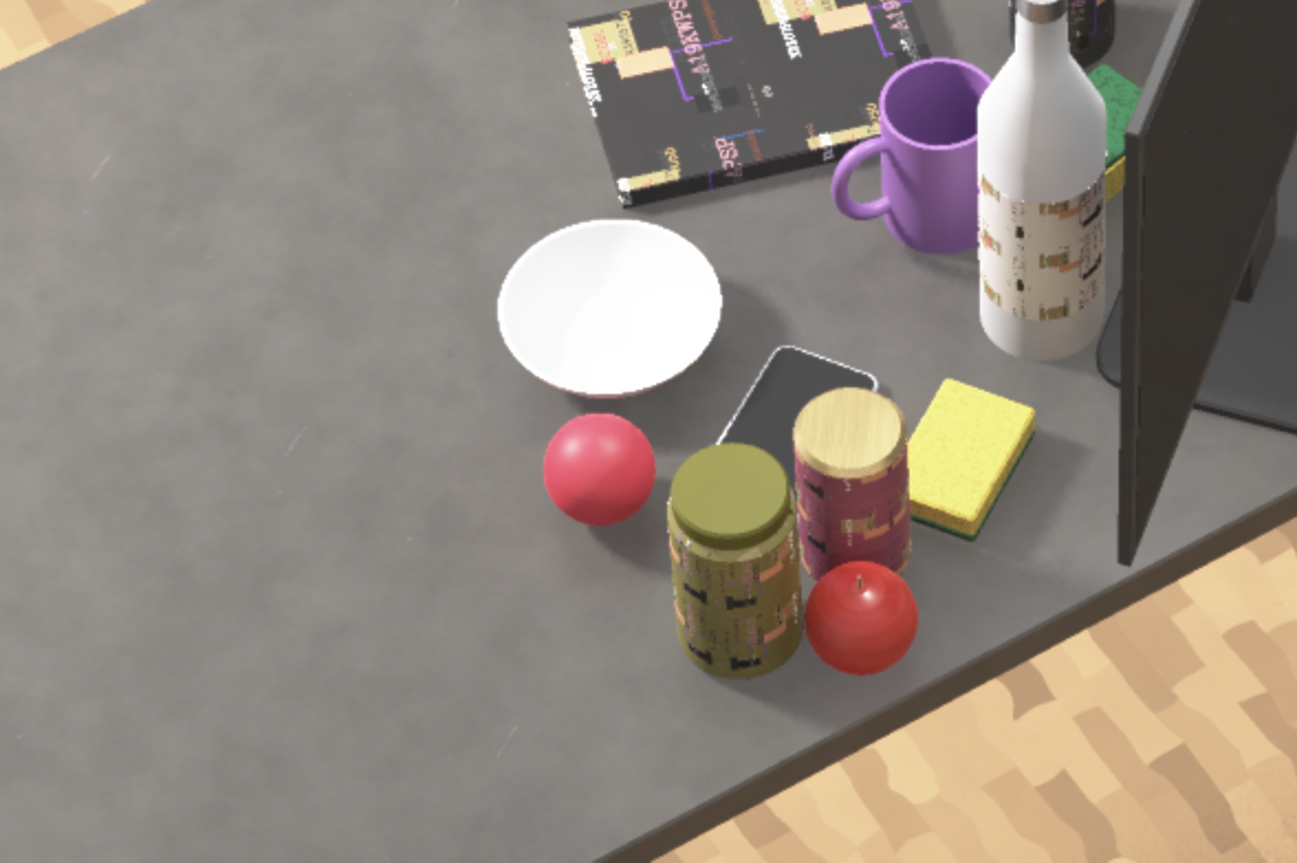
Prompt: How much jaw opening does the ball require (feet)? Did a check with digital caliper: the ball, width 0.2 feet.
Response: 0.2 feet

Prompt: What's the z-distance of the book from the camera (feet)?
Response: The depth is 10.8 feet.

